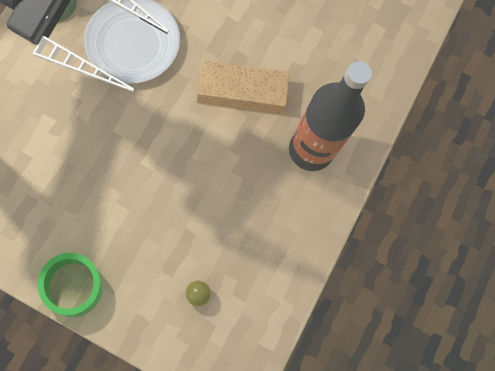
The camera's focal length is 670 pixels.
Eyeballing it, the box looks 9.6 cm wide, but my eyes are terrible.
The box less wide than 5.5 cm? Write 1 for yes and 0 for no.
0
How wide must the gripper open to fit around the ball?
3.8 cm
